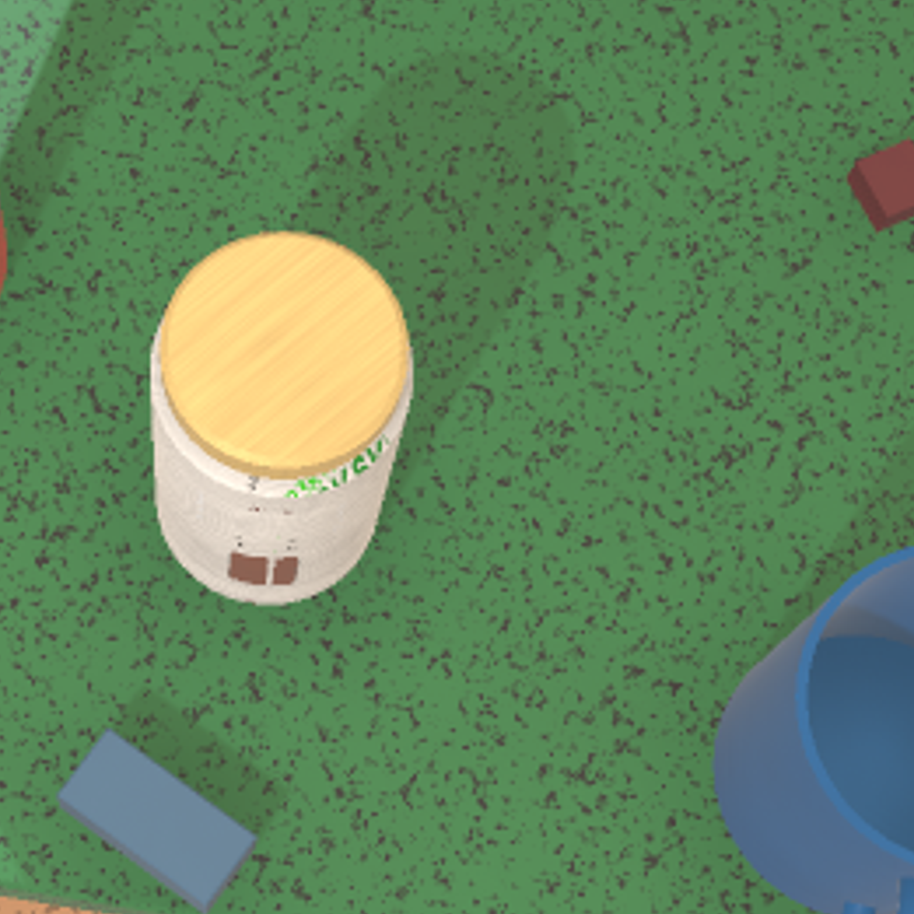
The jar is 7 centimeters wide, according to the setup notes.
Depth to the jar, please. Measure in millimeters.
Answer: 663 millimeters
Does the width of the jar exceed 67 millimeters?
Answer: yep
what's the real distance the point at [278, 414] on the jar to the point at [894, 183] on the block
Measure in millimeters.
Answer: 287 millimeters
